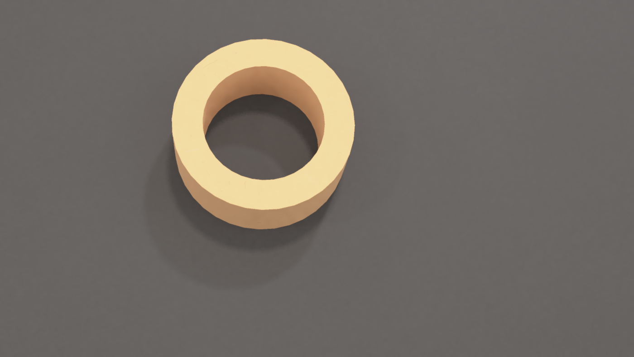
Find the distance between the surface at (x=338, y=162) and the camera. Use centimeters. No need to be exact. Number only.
25
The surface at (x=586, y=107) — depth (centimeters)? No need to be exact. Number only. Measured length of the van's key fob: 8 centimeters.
29
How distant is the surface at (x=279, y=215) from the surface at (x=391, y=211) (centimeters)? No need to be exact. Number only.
3
